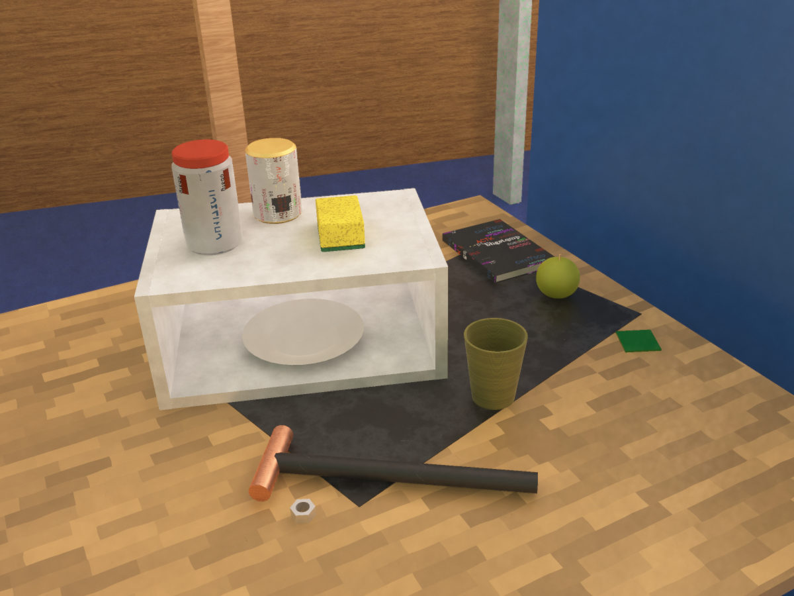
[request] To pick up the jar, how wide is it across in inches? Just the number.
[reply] 3
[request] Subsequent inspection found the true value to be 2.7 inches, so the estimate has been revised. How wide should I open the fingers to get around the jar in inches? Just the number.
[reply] 2.7
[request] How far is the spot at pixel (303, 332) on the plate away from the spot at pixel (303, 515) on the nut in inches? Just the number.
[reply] 13.1
